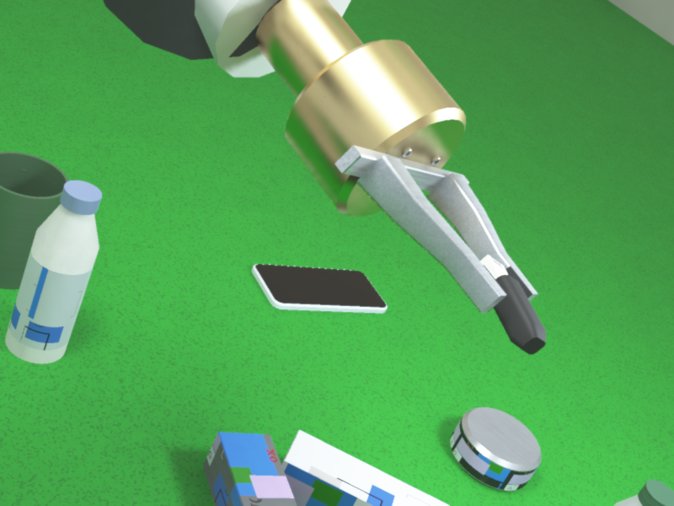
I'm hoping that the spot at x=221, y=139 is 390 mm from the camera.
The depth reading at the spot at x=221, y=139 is 1337 mm.
